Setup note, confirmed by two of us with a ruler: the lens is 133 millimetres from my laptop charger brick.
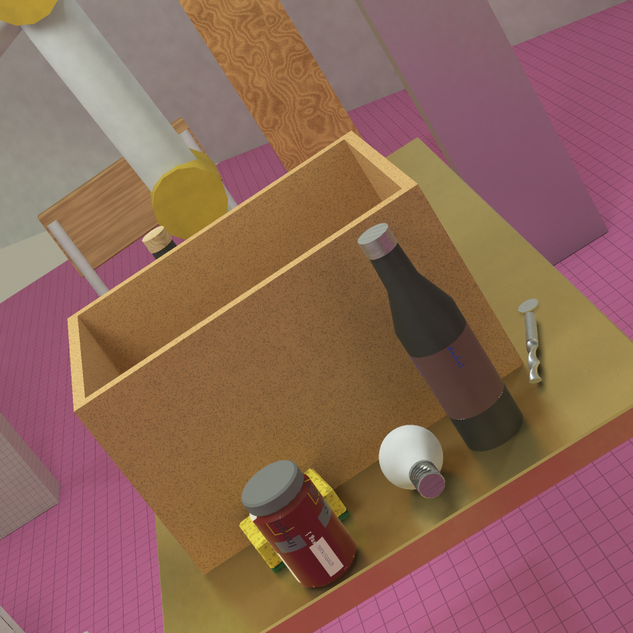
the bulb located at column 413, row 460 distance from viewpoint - 1095 millimetres
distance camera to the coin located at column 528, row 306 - 1298 millimetres
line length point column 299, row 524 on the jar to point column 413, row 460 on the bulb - 120 millimetres
